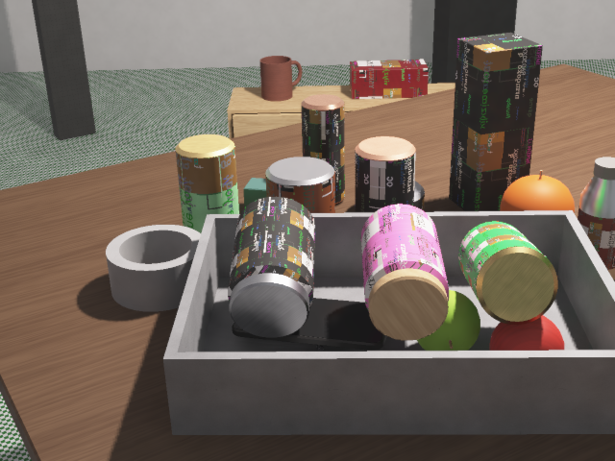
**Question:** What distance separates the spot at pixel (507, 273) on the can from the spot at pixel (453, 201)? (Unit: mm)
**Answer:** 400 millimetres

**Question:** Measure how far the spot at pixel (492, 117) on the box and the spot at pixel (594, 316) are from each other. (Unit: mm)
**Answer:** 296 millimetres

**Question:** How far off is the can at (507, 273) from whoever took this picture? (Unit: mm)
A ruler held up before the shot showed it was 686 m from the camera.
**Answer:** Roughly 686 millimetres. The 686 m figure must have the wrong number or unit.

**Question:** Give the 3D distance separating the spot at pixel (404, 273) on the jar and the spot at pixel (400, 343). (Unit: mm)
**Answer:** 131 millimetres

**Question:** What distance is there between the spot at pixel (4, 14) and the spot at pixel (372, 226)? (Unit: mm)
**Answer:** 3595 millimetres

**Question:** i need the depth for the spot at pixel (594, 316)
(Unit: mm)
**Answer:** 775 millimetres

